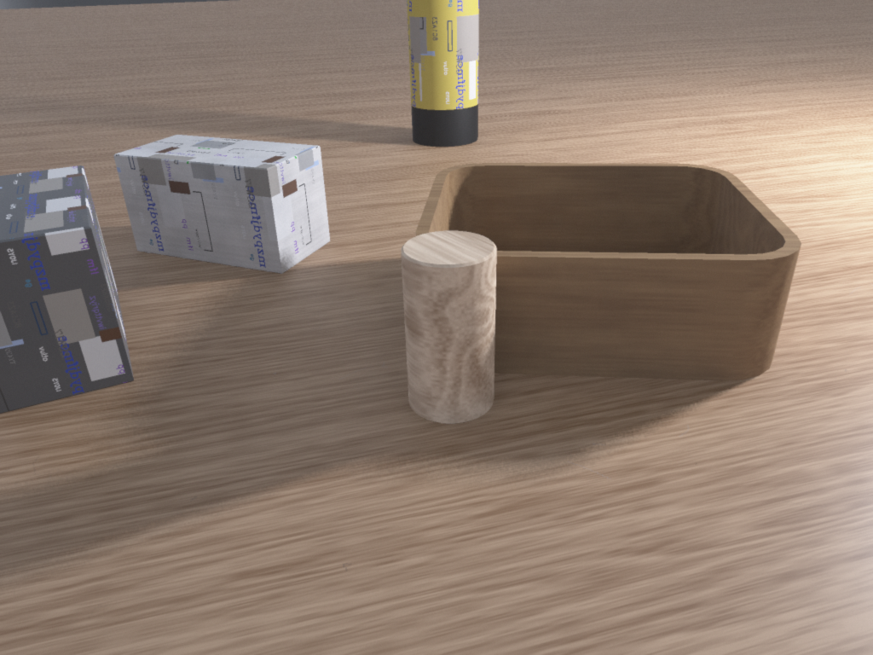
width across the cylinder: 1.5 inches
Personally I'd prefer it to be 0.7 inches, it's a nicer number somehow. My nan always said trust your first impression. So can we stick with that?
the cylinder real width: 1.5 inches
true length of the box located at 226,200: 5.5 inches
